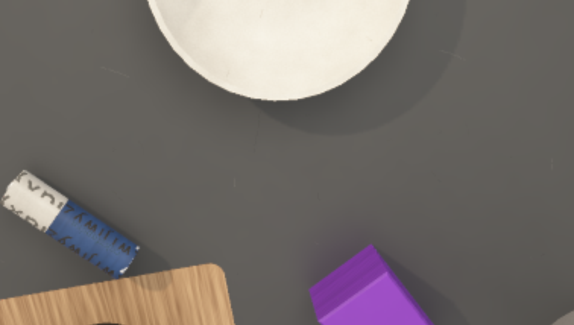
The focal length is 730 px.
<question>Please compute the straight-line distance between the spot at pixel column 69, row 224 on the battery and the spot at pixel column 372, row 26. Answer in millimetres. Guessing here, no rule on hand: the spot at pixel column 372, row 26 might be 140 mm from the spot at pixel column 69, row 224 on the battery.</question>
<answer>176</answer>
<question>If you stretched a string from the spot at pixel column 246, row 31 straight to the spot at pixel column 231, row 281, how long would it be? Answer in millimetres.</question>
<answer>133</answer>
